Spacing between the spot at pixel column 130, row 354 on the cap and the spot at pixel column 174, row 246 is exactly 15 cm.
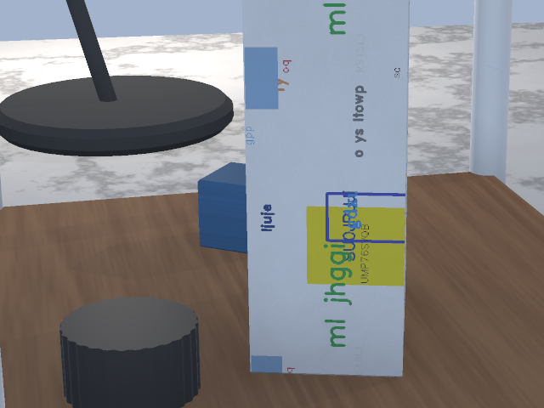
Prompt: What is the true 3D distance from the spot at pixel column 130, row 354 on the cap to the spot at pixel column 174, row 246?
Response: 15 cm

